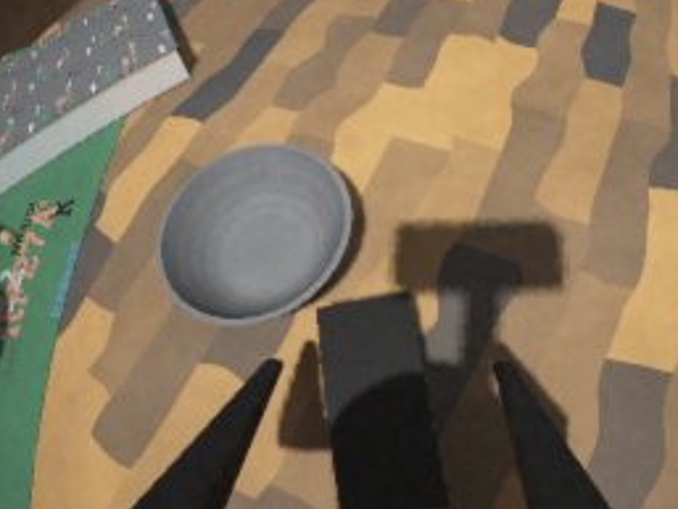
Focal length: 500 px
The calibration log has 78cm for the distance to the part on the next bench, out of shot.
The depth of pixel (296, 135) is 28cm.
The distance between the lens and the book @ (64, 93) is 30cm.
